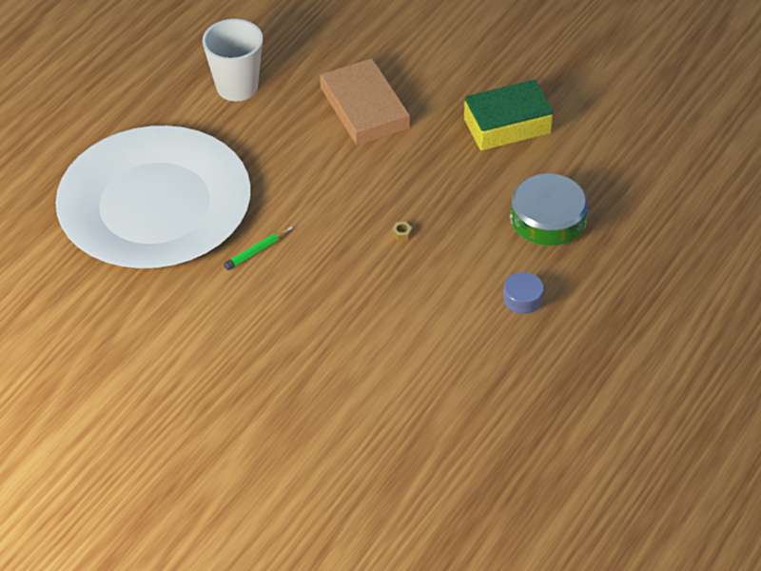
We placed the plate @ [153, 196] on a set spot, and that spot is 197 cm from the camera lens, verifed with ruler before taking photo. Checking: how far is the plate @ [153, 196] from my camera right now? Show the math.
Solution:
Depth = 197.0 cm, as given
Answer: 197.0 cm
